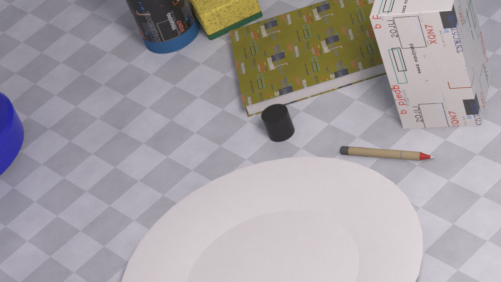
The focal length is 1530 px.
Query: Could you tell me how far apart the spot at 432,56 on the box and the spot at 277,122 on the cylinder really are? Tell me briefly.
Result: 0.17 meters
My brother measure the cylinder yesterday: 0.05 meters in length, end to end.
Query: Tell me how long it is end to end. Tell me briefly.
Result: According to the information above, 0.05 meters.
